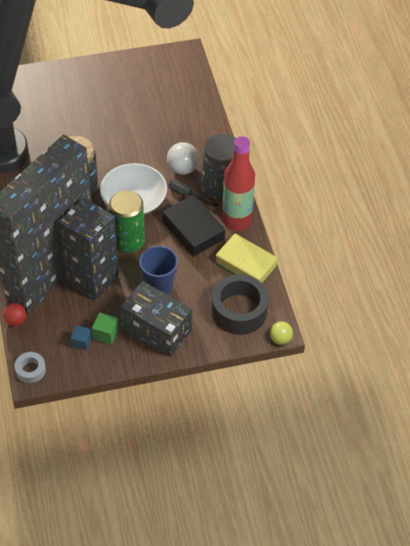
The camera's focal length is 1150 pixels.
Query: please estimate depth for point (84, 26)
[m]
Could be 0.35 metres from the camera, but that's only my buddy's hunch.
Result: 3.54 metres.
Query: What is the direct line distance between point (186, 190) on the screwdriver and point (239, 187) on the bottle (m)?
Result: 0.17 metres.
